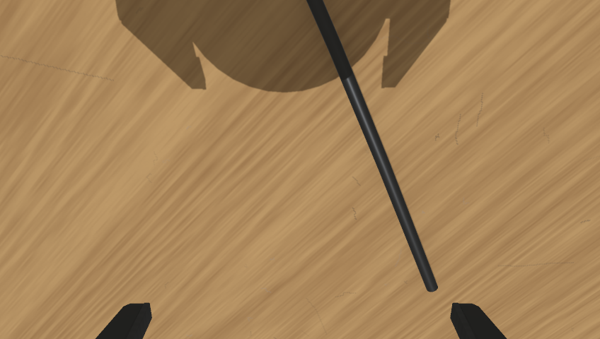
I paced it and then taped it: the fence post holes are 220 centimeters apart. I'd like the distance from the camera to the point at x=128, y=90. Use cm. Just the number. 19.3
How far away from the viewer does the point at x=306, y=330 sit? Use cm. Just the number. 24.7
